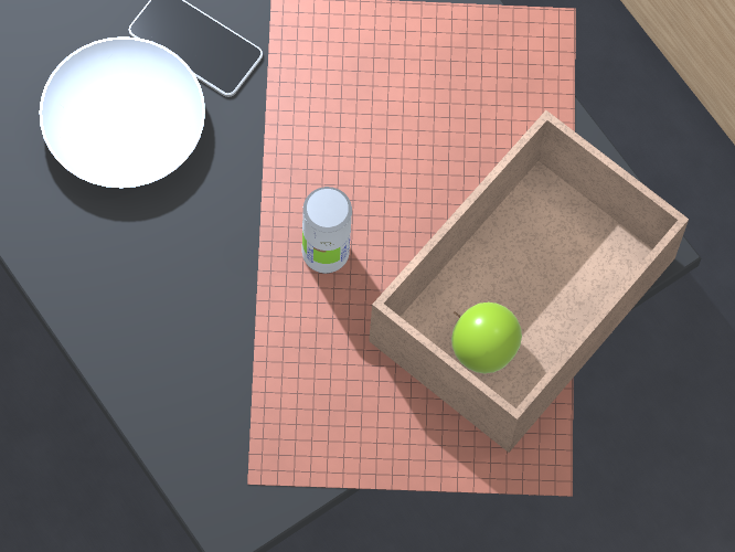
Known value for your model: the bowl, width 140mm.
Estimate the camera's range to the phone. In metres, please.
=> 2.56
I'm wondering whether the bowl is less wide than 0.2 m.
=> Yes.
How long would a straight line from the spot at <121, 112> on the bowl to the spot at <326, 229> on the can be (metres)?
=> 0.25
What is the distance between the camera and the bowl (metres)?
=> 2.53
